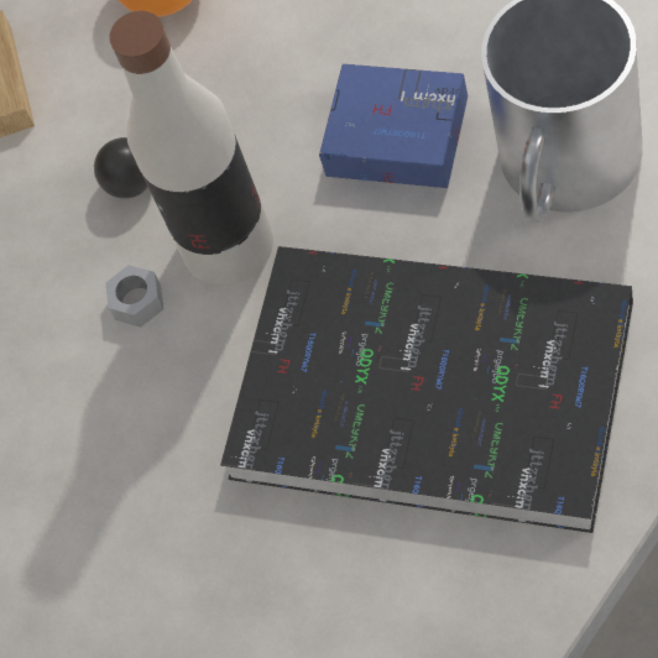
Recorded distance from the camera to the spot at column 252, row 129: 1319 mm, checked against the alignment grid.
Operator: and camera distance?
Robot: 1319 mm
